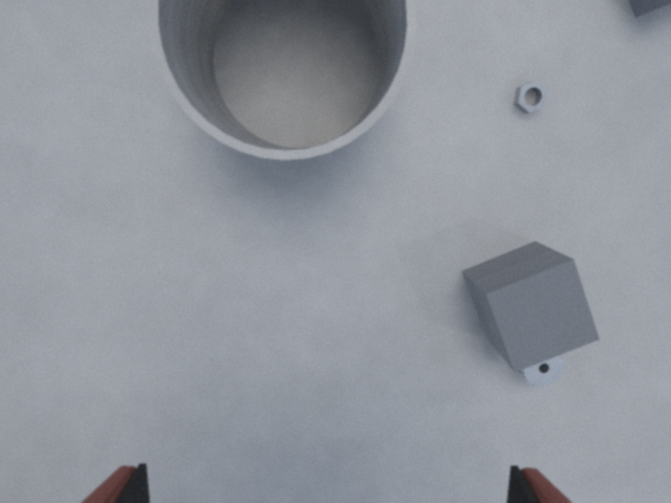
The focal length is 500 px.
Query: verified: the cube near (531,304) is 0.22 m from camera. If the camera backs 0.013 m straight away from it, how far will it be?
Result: 0.233 m.
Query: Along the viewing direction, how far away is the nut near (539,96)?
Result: 0.236 m.
